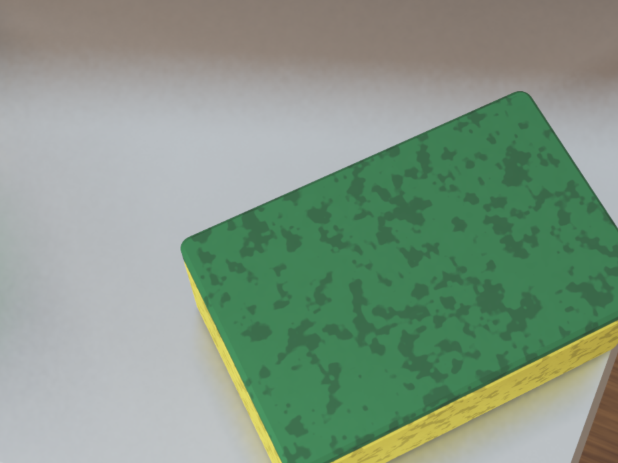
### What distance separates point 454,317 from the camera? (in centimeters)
about 24.3 centimeters

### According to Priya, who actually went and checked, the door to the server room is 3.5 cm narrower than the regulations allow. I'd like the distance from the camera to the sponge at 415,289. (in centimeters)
about 24.5 centimeters

